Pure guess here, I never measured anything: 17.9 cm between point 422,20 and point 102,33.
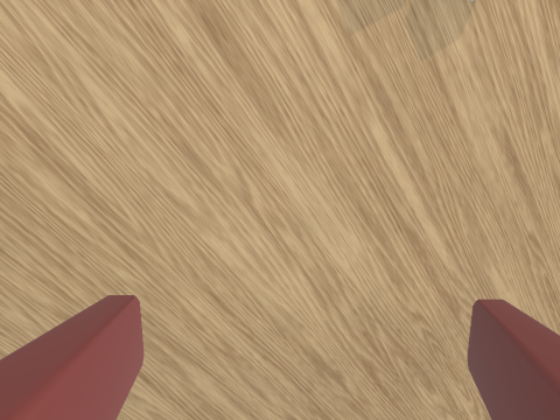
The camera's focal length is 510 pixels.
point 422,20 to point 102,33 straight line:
18.5 cm
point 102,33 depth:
27.4 cm
